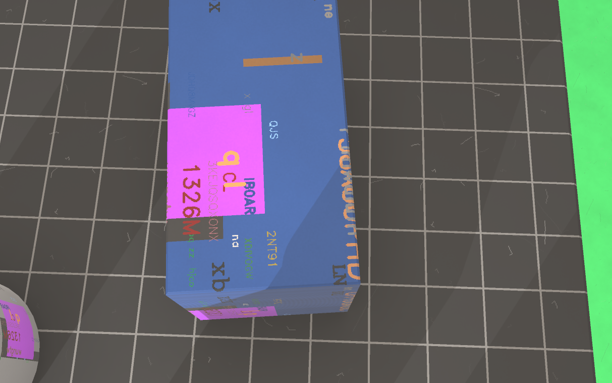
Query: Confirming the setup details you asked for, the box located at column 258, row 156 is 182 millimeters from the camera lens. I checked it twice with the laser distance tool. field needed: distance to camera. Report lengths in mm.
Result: 182 millimeters
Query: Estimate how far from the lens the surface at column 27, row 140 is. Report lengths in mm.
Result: 249 millimeters
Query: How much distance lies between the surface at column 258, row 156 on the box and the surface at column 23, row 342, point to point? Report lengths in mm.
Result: 103 millimeters
